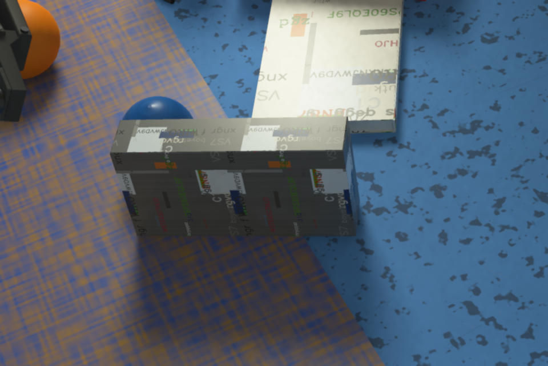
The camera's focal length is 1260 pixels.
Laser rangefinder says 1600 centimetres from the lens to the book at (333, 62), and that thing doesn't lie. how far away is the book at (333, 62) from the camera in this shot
It looks closer to 114.3 centimetres, so I'd double-check that 1600 centimetres.
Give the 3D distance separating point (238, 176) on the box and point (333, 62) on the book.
21.1 centimetres
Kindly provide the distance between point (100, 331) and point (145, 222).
10.2 centimetres
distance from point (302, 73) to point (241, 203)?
18.8 centimetres
